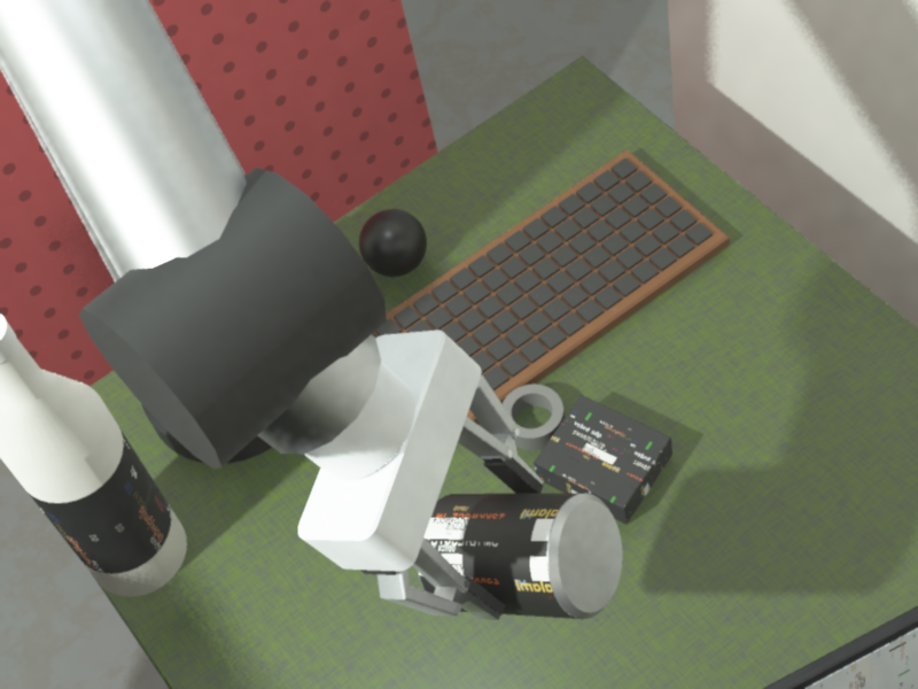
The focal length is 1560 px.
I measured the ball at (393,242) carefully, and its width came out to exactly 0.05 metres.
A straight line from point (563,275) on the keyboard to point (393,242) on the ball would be 0.13 metres long.
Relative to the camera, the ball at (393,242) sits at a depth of 1.16 metres.
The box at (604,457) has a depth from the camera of 1.06 metres.
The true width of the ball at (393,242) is 0.05 metres.
